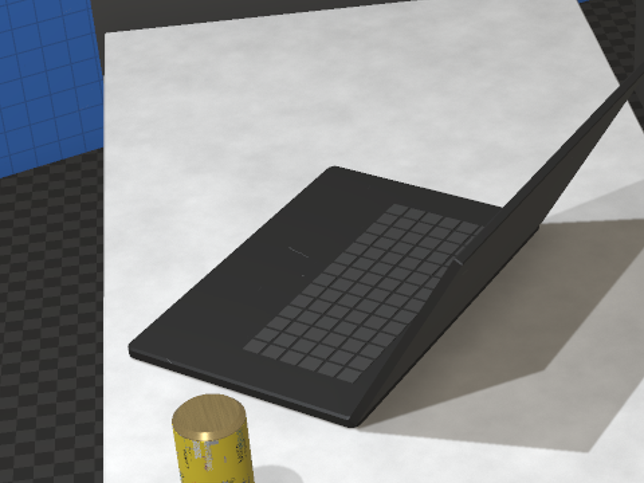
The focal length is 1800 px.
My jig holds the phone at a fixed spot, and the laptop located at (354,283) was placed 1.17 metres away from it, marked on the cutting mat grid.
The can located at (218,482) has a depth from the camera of 0.92 metres.
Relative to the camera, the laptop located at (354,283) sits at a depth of 1.17 metres.
